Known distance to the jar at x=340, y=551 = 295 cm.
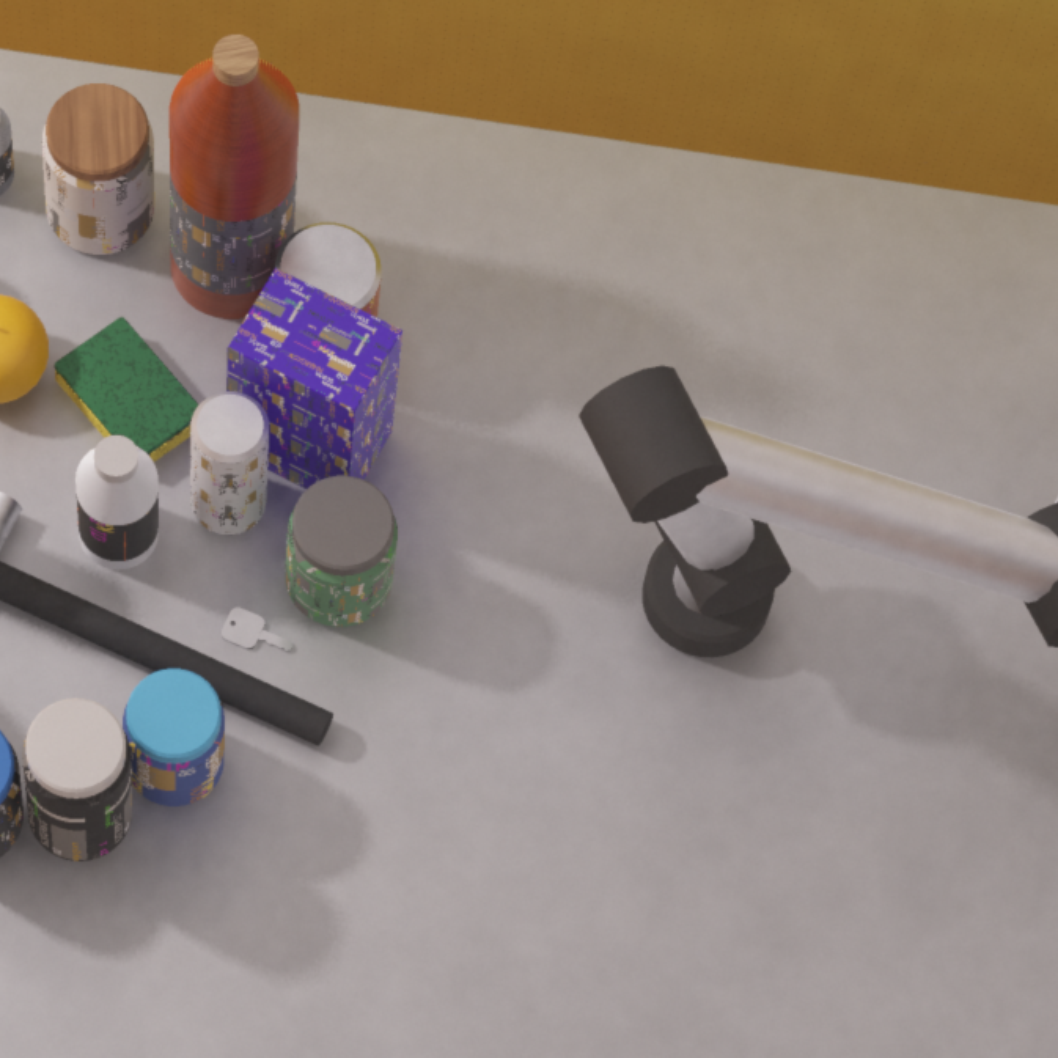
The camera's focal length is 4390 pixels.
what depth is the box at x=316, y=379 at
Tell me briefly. 293 cm.
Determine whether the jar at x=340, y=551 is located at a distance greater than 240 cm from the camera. yes
